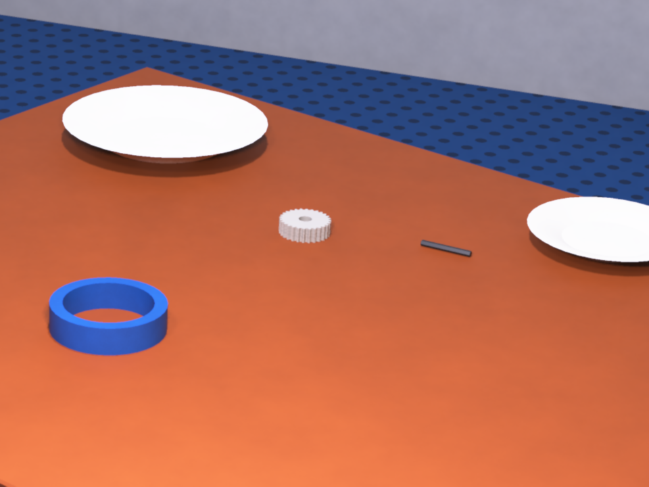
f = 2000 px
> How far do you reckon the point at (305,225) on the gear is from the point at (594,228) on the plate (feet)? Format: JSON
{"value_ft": 0.9}
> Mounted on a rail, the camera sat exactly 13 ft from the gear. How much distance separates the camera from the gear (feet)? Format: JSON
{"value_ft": 13}
